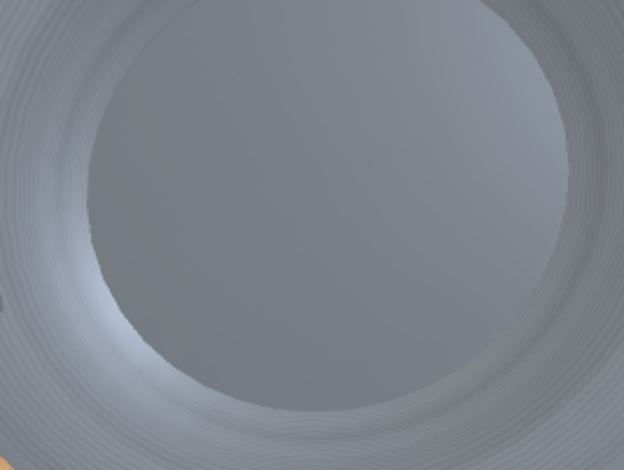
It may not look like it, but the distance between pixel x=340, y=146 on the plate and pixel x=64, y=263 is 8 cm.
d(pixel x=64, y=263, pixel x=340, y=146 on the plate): 8 cm
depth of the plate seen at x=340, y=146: 23.2 cm
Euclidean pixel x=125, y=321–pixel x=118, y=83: 6.8 cm
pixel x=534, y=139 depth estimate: 23.9 cm
